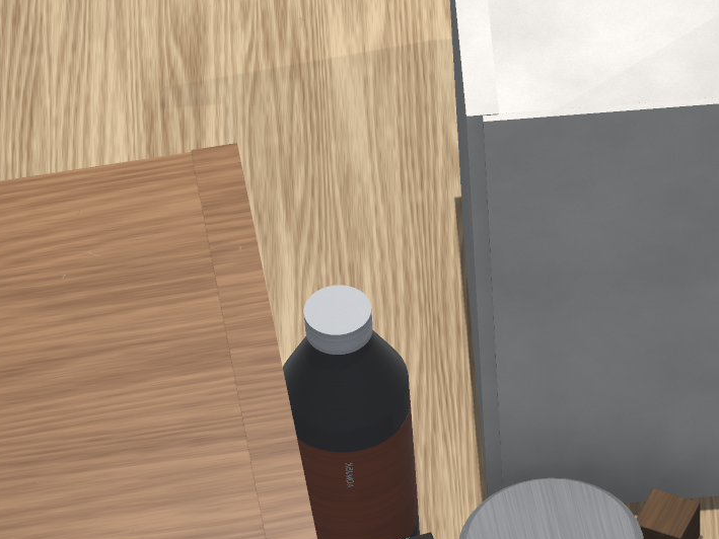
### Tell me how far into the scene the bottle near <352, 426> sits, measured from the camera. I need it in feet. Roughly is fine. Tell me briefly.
7 ft.

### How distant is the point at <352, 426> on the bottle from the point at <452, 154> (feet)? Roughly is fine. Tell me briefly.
roughly 1 ft

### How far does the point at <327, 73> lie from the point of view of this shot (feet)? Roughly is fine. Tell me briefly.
8 ft.

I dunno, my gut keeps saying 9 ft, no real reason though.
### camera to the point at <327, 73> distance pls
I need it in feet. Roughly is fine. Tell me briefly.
8 ft or so.

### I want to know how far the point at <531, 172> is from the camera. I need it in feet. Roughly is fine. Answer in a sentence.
The depth is 7 ft.

